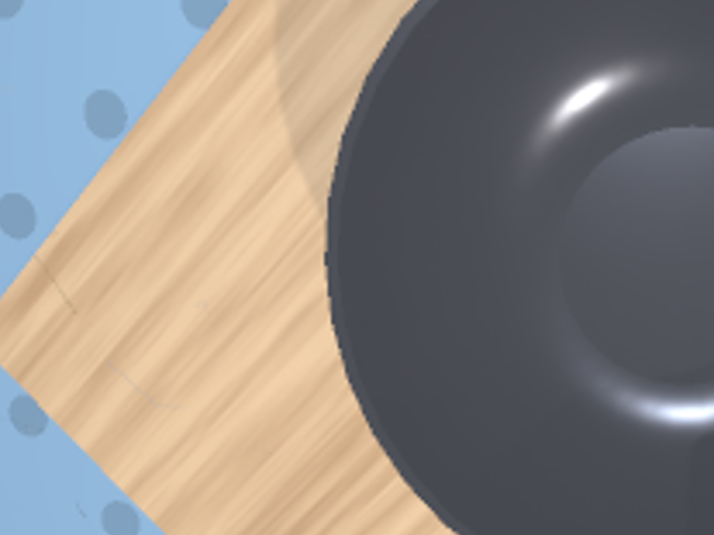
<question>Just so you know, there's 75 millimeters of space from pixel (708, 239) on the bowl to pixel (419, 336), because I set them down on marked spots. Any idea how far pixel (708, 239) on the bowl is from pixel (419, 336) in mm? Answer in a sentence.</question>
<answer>It comes to 75 millimeters.</answer>
